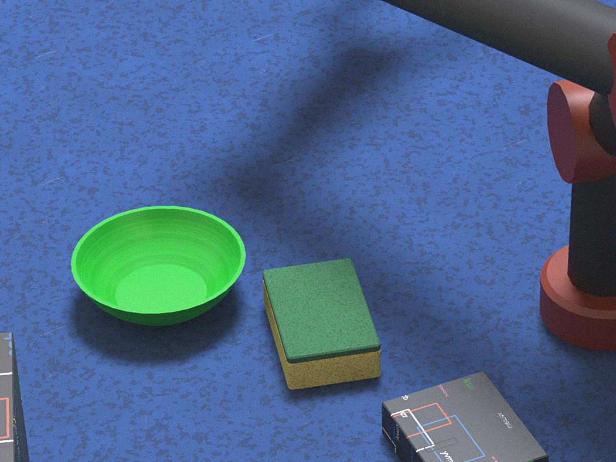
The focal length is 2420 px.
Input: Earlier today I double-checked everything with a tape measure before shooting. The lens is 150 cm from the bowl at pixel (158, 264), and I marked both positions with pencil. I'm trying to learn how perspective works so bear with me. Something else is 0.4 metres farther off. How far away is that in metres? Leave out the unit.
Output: 1.9
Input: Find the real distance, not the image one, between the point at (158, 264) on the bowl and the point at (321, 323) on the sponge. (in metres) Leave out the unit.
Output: 0.14
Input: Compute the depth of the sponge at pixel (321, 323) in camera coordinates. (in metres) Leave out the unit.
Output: 1.42
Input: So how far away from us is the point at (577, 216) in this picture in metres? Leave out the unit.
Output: 1.4
